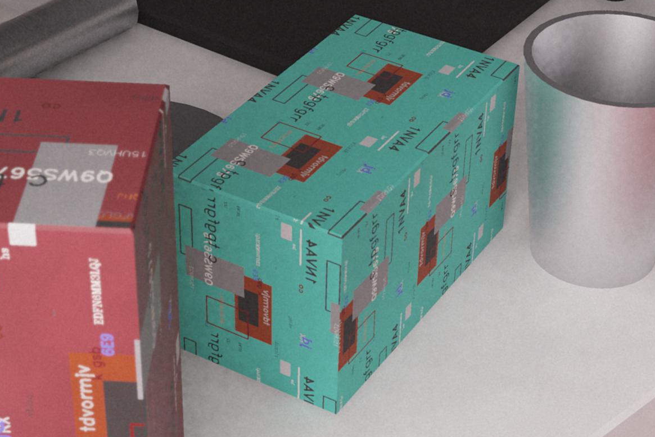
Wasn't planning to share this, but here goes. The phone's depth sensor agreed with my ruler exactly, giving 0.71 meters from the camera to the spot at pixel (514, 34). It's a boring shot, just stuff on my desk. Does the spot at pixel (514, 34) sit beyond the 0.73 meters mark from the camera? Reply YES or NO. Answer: NO
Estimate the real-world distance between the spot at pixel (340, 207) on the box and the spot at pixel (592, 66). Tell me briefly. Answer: It comes to 0.135 meters.
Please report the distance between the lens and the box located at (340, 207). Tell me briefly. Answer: 0.479 meters.
